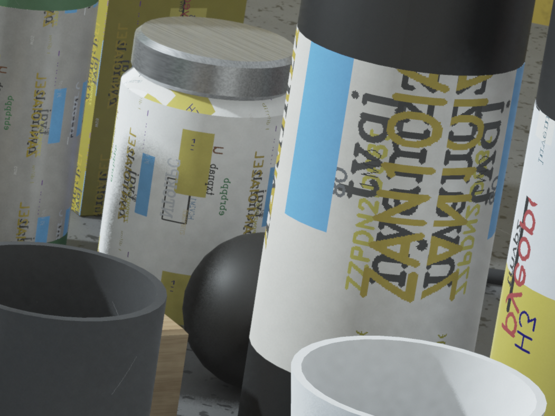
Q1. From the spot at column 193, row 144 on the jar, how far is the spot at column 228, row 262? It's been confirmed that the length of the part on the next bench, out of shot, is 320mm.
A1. Straight line: 59mm.

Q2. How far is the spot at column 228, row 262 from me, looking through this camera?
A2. I'd estimate 1155mm.

